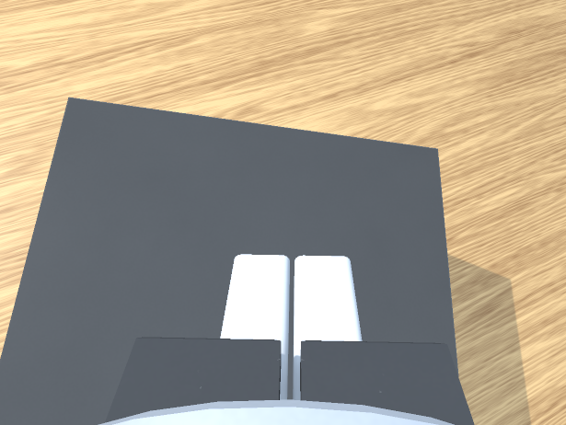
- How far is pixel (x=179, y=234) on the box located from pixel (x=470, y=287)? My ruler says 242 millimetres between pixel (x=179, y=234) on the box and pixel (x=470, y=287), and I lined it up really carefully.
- 242 millimetres
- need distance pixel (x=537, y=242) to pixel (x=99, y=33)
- about 394 millimetres
